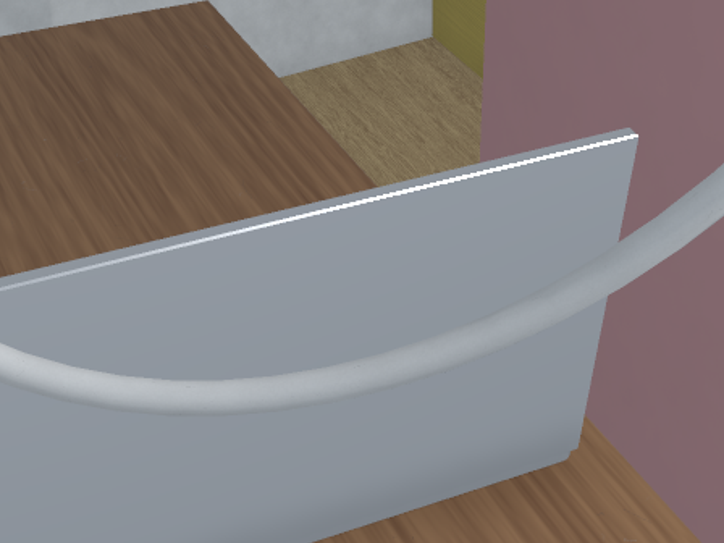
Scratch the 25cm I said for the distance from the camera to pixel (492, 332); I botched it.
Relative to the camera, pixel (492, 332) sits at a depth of 48.4cm.
